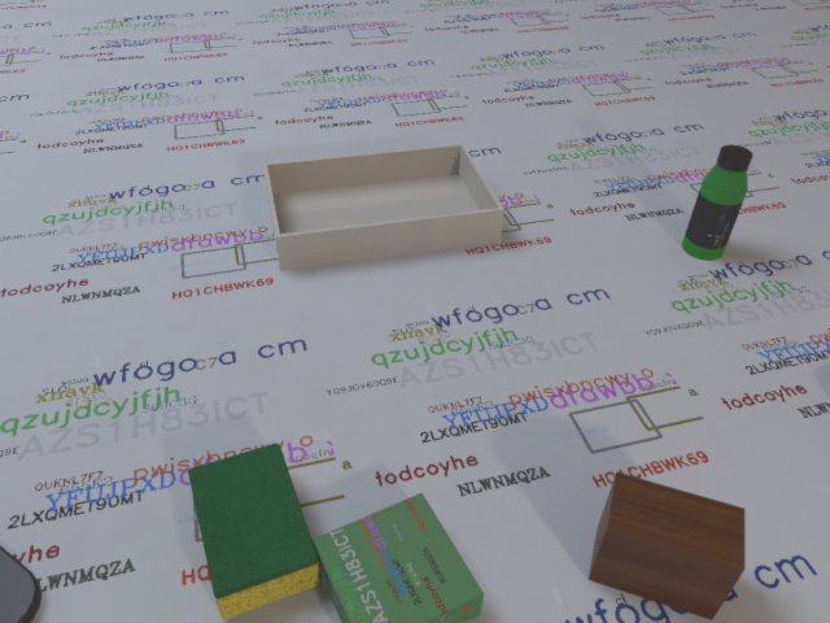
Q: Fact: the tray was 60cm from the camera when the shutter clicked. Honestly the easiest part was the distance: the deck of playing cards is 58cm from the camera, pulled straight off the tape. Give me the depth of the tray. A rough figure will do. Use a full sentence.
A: The camera is separated from the tray by 60cm.
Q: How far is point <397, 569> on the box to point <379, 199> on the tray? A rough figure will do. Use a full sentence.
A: The direct distance between point <397, 569> on the box and point <379, 199> on the tray works out to 35cm.
